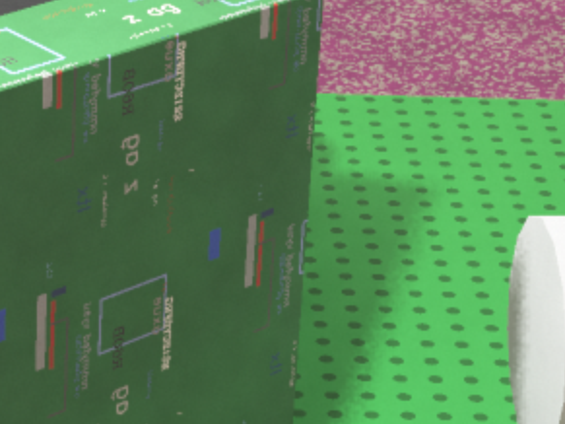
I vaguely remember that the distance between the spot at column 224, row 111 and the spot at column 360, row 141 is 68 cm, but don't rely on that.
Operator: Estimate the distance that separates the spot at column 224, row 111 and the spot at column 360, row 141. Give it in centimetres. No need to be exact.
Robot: 60 cm.
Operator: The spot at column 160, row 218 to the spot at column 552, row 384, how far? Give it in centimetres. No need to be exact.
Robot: 20 cm.
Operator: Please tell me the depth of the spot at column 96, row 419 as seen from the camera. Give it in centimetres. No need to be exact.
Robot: 109 cm.
